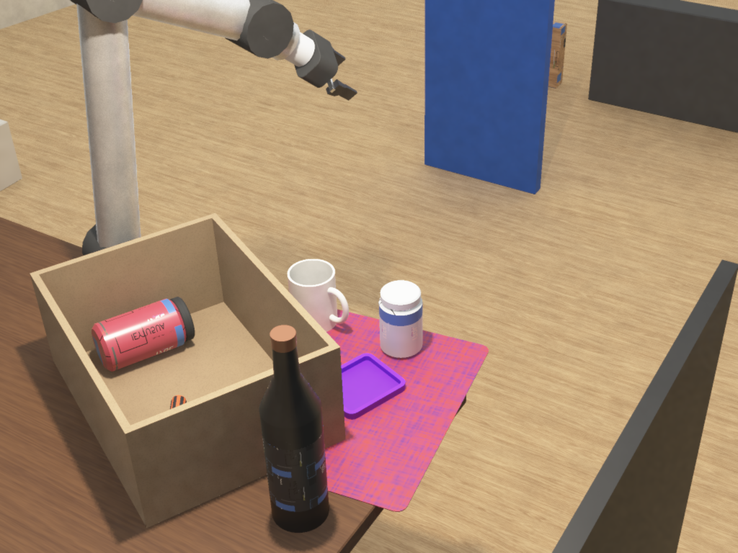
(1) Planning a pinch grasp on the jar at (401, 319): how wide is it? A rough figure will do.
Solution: Roughly 6 centimetres.
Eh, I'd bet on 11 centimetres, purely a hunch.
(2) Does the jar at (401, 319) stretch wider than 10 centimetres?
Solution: No.
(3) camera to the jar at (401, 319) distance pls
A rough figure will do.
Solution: Roughly 157 centimetres.
